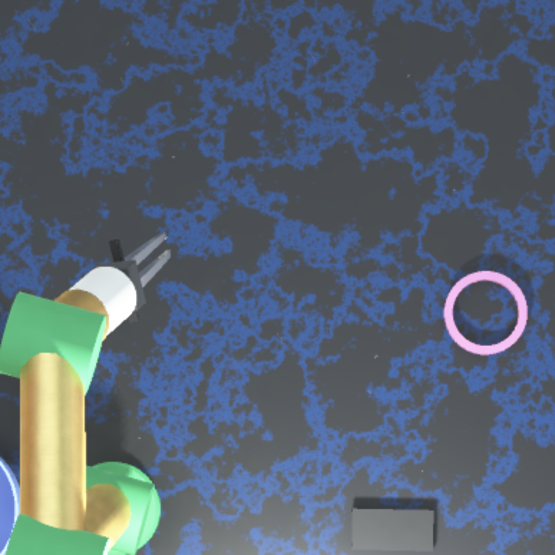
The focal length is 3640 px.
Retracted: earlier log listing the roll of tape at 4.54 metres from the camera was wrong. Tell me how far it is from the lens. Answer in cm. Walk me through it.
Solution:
Real size ≈ 9.3 cm
Endpoints: (445, 312), (527, 312)
Size in the image = 527 - 445 = 82 px
Distance from the camera = focal length × real size / size in the image = 3640 × 9.3 / 82 = 412.8 cm
